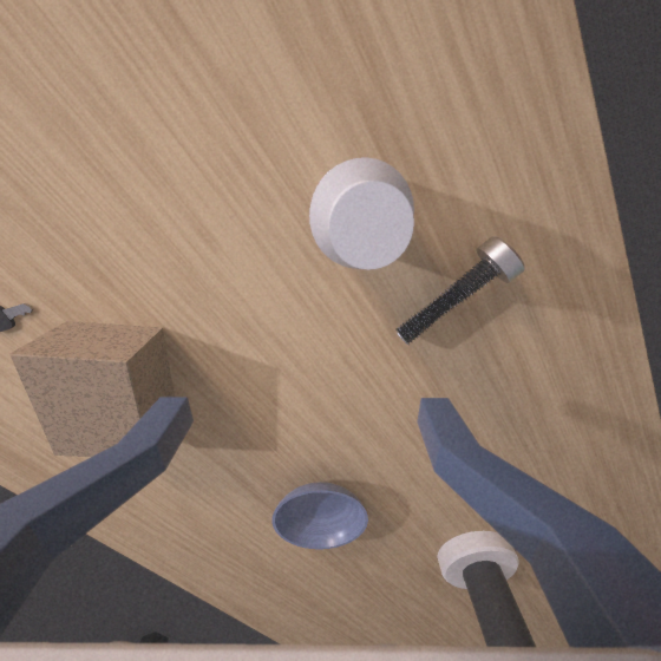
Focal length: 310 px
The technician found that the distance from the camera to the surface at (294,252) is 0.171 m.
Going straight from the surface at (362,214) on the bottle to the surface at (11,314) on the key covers 0.221 m.
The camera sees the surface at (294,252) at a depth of 0.171 m.
